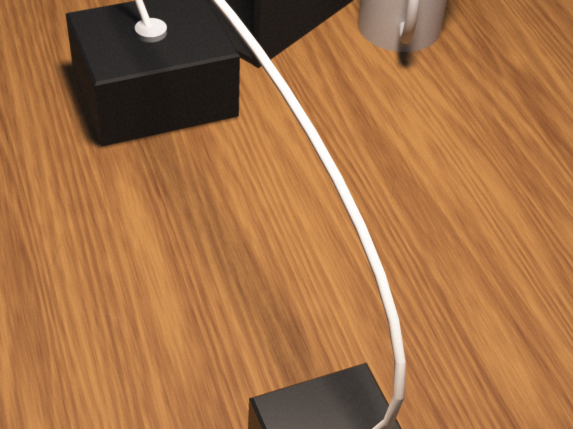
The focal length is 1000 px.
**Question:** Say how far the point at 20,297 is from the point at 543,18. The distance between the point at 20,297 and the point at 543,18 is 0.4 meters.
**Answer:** 0.4 meters

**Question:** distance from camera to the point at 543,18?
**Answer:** 0.684 meters

